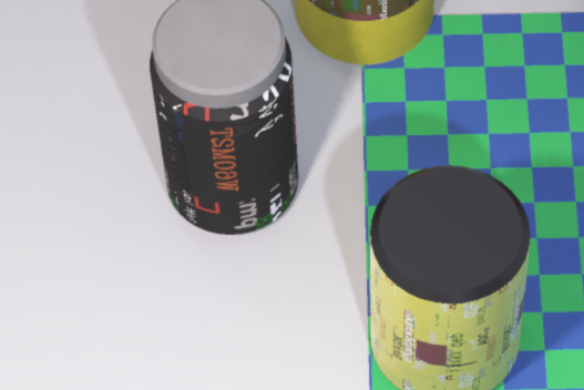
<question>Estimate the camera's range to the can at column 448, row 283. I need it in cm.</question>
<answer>roughly 105.5 cm</answer>
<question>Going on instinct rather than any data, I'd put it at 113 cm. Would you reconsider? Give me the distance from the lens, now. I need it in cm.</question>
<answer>roughly 105.5 cm</answer>
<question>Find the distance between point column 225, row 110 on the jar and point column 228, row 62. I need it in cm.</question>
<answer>roughly 2.3 cm</answer>
